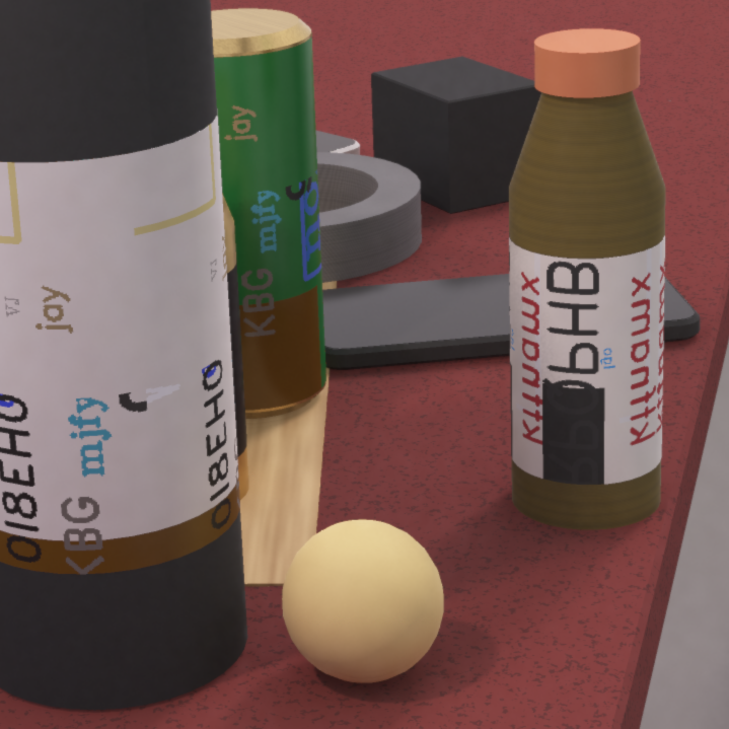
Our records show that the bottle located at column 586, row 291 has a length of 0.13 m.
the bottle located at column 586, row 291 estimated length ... 0.13 m
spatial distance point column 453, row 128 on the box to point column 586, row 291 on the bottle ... 0.28 m
